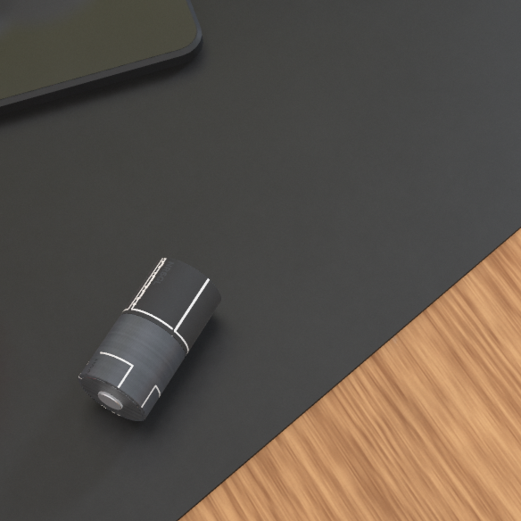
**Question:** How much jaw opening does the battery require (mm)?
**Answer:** 25 mm

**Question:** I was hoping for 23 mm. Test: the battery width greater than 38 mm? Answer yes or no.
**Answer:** no

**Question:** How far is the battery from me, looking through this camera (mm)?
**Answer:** 484 mm

